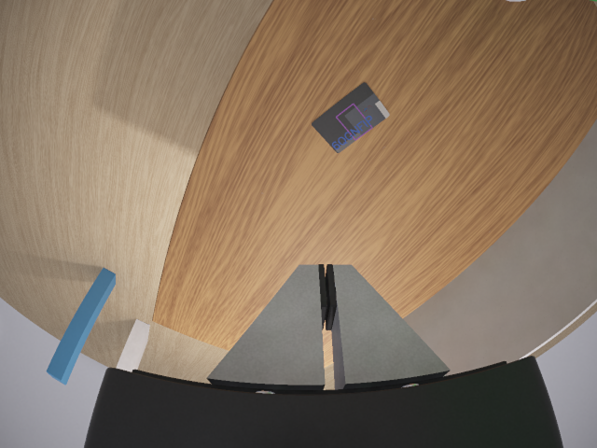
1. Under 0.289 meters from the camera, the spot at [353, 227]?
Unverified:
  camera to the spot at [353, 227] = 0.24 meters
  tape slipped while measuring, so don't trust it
no
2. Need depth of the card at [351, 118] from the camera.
0.311 meters
